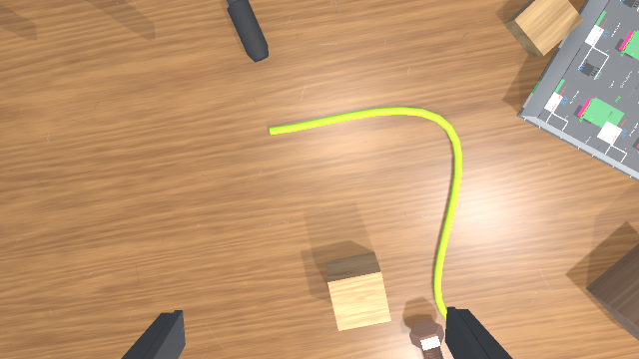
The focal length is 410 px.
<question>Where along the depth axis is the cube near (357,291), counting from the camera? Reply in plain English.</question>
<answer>The camera is 31.3 centimetres from the cube near (357,291).</answer>
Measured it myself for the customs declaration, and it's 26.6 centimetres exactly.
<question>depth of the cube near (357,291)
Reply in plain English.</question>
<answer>The stated value is 26.6 centimetres.</answer>
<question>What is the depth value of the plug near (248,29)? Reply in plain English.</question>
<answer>It's 25.5 centimetres away.</answer>
